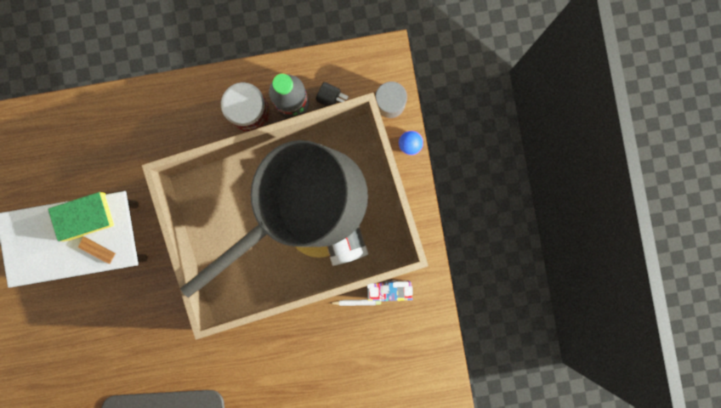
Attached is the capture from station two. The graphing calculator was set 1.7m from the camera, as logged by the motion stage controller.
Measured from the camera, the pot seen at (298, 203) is 1.69m away.
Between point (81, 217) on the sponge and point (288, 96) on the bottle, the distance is 0.39m.
